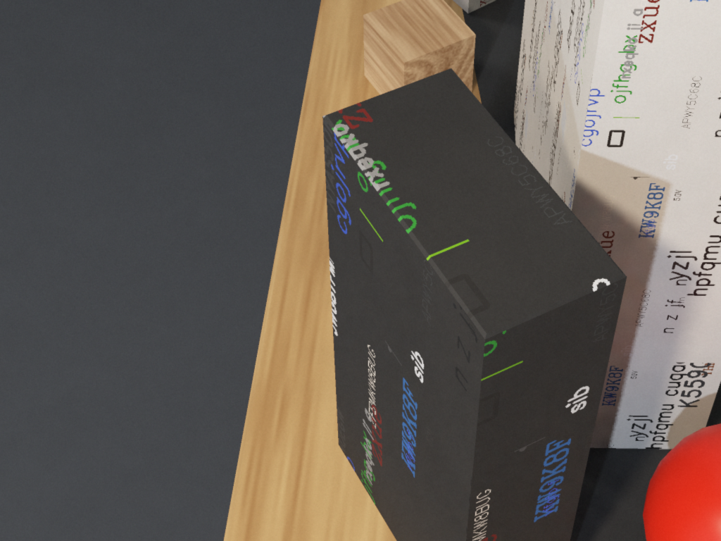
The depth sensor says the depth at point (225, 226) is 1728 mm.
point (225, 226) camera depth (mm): 1728
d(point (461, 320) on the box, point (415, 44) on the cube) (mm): 260
